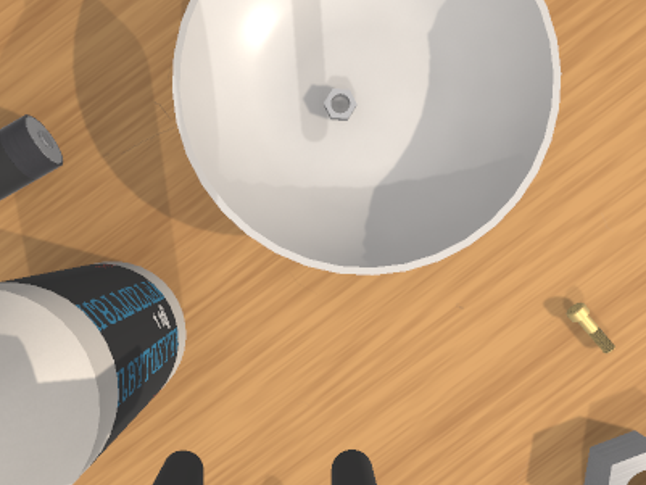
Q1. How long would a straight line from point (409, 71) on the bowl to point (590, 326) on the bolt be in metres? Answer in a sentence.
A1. Point (409, 71) on the bowl and point (590, 326) on the bolt are 0.141 meters apart.

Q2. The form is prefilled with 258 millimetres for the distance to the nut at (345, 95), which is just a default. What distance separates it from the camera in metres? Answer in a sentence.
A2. The nut at (345, 95) is at a depth of 0.259 meters.

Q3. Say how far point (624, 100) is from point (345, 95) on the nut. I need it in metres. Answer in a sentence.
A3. The vector from point (345, 95) on the nut to point (624, 100) has a length of 0.129 meters.

